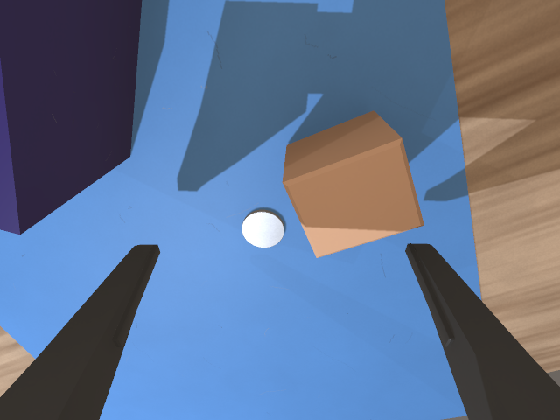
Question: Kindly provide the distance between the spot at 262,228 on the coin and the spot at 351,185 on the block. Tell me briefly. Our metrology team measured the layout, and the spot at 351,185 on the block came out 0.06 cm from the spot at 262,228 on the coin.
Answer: 0.06 cm can't be right. It looks like about 0.06 metres.

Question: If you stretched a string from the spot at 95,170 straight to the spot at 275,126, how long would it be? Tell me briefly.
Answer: The distance is about 0.063 metres.

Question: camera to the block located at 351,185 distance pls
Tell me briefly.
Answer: About 0.09 metres from the camera.

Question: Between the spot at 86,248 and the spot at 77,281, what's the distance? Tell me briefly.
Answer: ~0.023 metres

